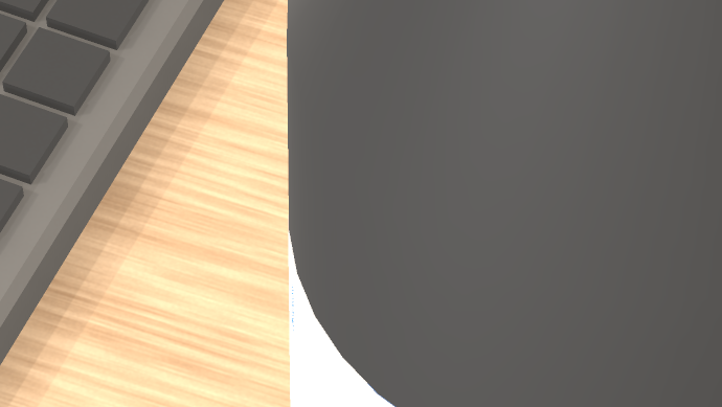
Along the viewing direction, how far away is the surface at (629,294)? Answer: approximately 23.1 cm
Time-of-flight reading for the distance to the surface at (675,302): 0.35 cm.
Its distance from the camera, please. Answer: I think there's been a mix-up: it looks like 23.2 cm, not 0.35 cm.
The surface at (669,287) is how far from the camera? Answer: approximately 23.1 cm
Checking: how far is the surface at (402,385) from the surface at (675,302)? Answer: approximately 4.1 cm
